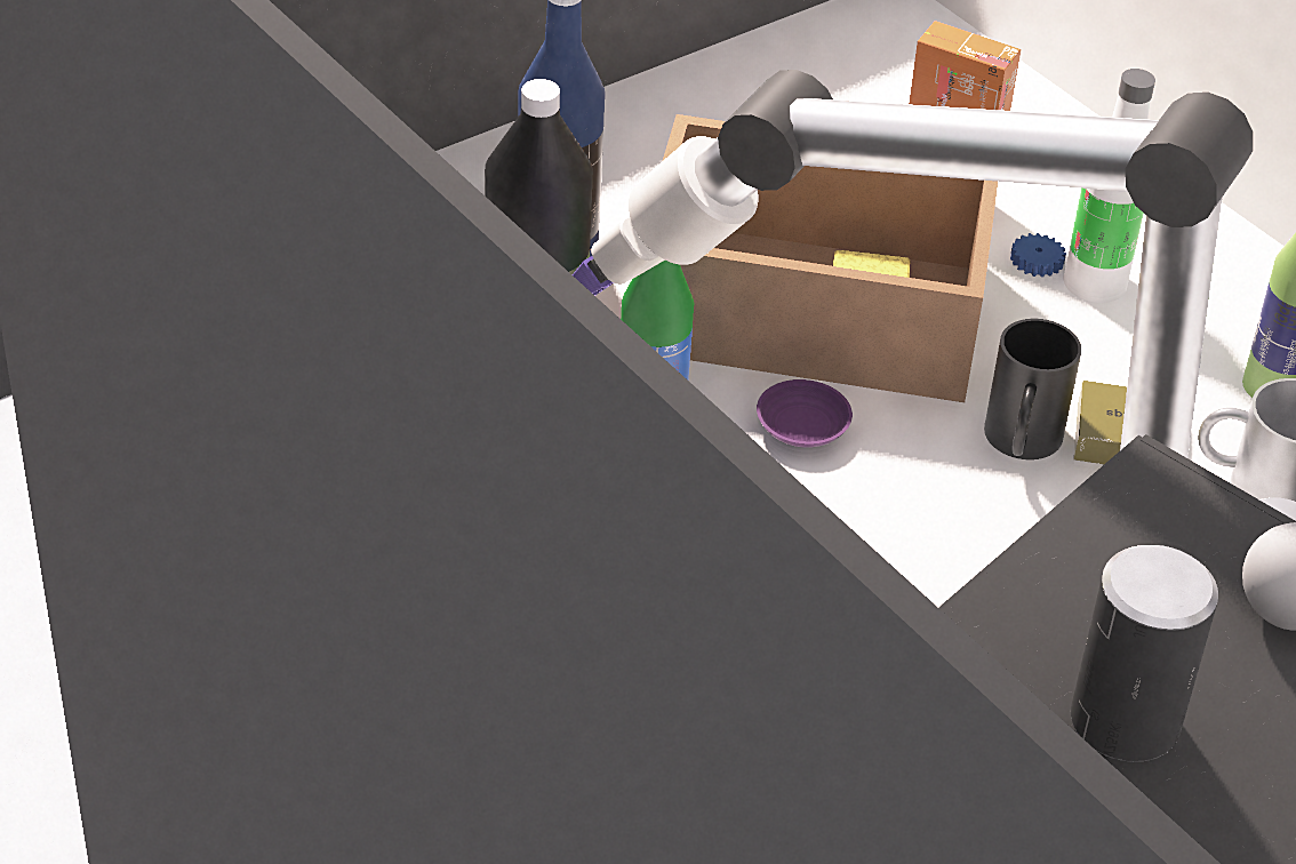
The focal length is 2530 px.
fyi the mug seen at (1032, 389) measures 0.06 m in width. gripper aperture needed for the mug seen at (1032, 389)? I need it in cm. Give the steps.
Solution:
Real span = 6.0 cm (your figure)
No estimate is needed, so the answer is 6.0 cm.
